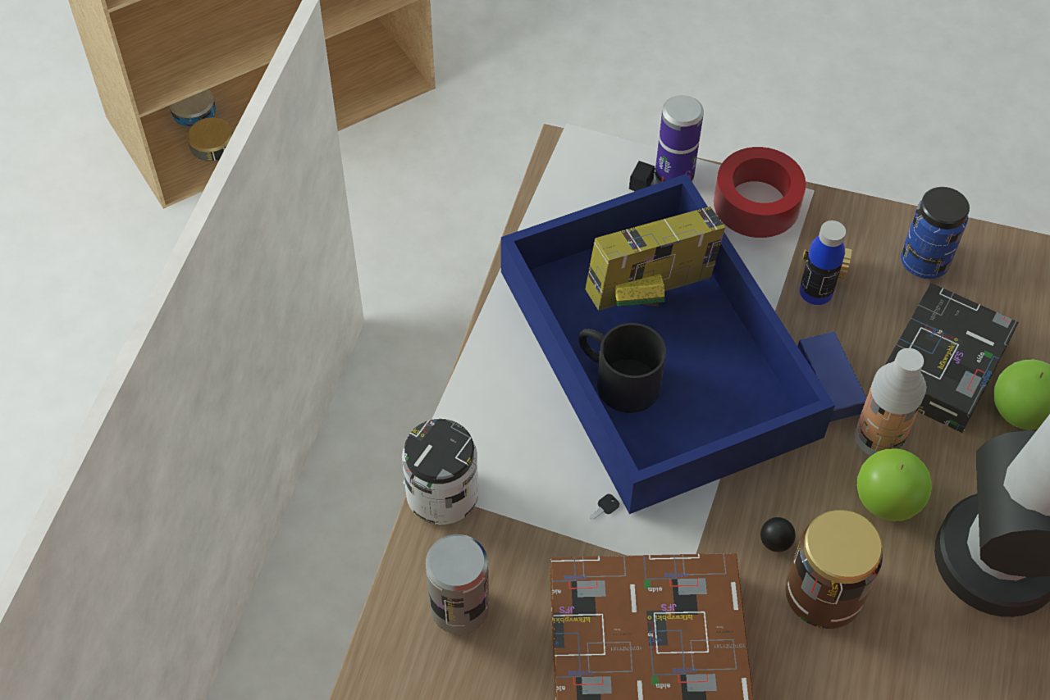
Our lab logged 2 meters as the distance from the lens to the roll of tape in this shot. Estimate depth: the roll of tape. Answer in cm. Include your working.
Depth = 200.0 cm (as stated)
So the depth is 200.0 cm.
